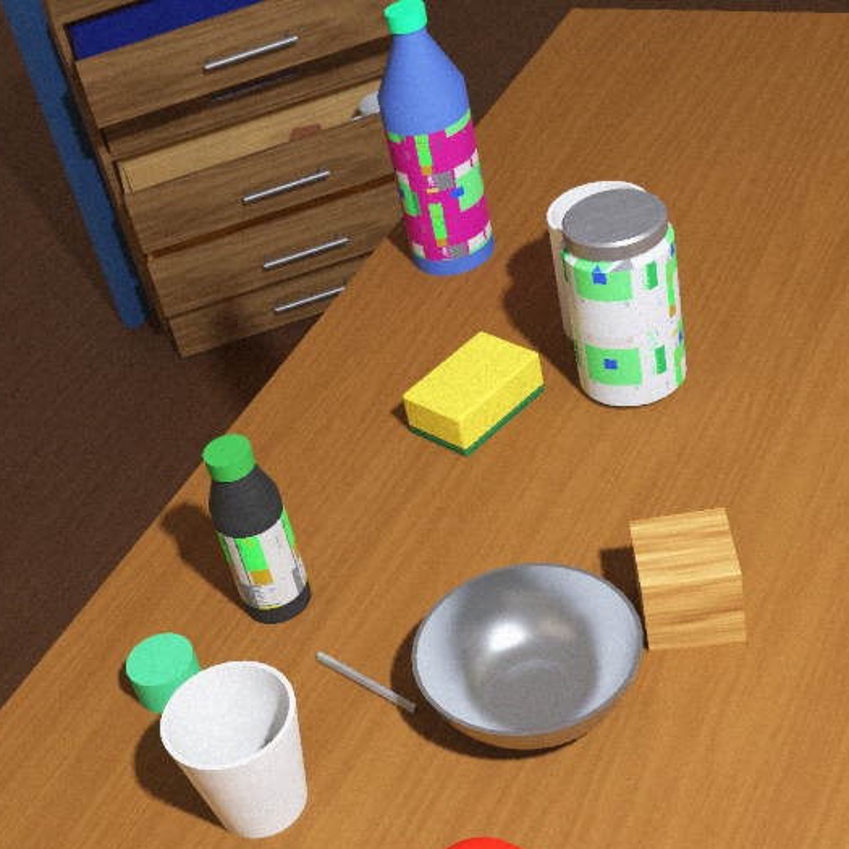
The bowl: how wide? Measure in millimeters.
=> about 132 mm
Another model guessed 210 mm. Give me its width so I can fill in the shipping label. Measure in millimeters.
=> about 132 mm
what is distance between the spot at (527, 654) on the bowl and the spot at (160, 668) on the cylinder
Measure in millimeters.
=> about 229 mm
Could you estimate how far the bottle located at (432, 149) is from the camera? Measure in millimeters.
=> about 1194 mm
